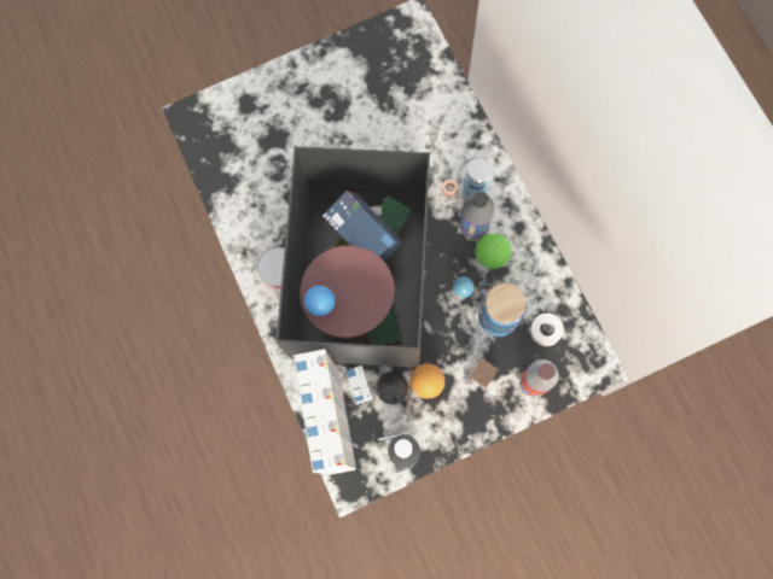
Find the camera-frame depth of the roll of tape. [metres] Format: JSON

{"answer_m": 1.67}

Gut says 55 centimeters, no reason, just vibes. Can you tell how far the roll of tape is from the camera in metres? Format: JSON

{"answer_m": 1.67}

